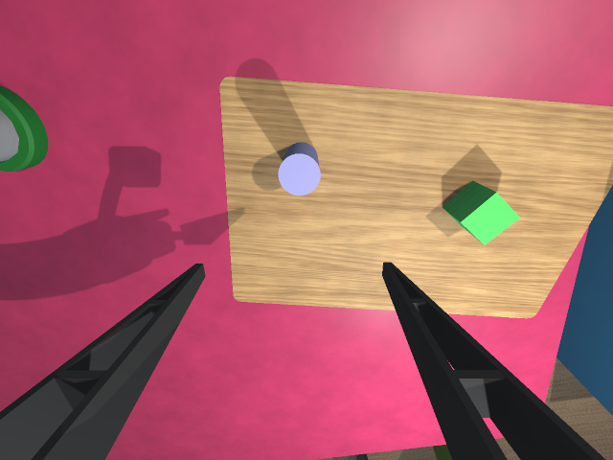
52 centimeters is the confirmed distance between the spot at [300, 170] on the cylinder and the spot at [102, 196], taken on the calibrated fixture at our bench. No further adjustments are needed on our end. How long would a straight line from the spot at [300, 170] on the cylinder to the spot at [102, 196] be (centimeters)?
52

